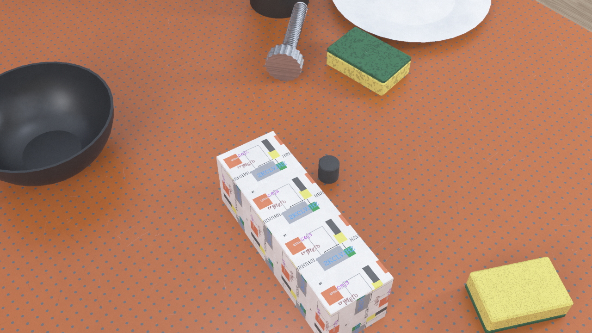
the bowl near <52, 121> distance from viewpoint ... 82.3cm
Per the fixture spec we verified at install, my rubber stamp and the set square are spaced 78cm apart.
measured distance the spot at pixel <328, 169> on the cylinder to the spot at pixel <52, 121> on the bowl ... 34.8cm
